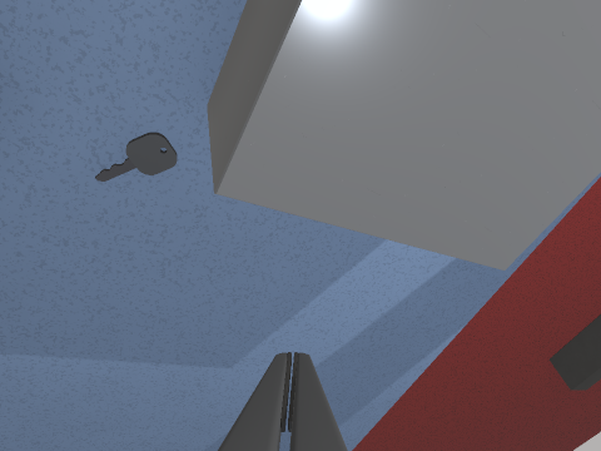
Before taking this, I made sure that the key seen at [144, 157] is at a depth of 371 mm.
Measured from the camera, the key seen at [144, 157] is 371 mm away.
